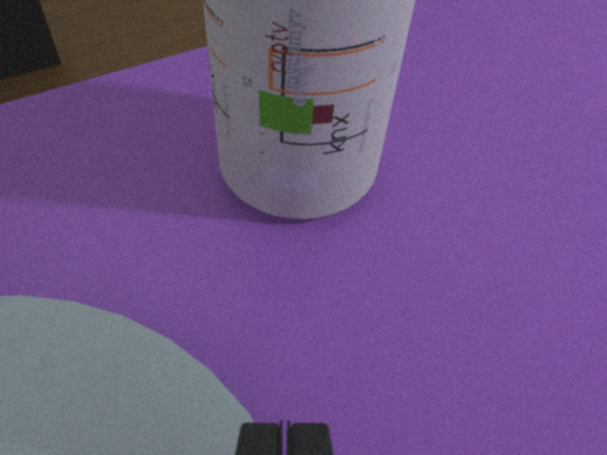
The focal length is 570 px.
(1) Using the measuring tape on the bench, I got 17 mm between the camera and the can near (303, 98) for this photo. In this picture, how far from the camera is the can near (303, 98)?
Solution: I think there's been a mix-up: it looks like 17.2 cm, not 17 mm.
